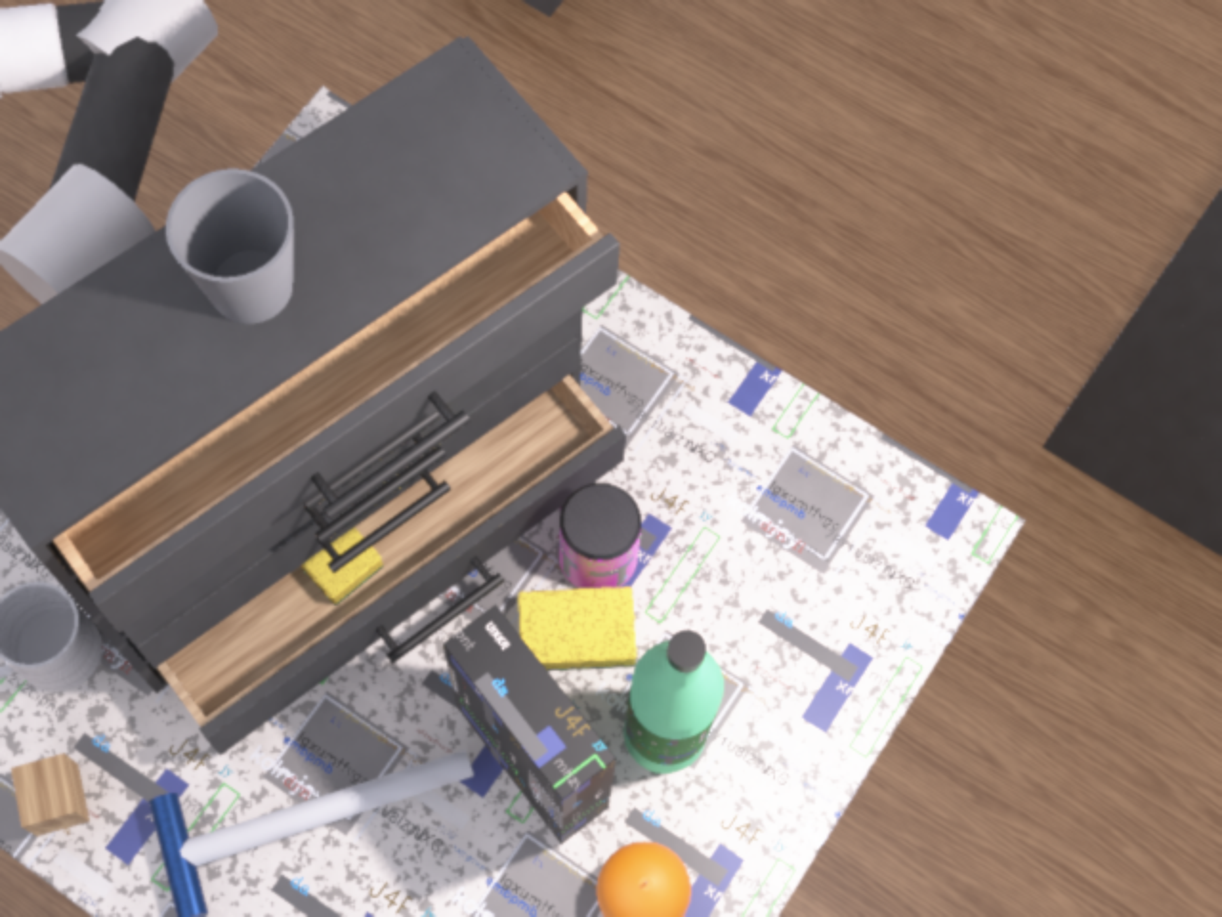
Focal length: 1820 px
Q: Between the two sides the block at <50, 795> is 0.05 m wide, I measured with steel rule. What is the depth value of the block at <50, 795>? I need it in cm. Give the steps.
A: Physical size = 5.0 cm (from the question)
Edge pixels: (18, 801), (82, 788)
Size in the image = sqrt((82 - 18)^2 + (801 - 788)^2) = 65 px
Distance = focal length * physical size / size in the image = 1820 * 5.0 / 65 = 140.0 cm
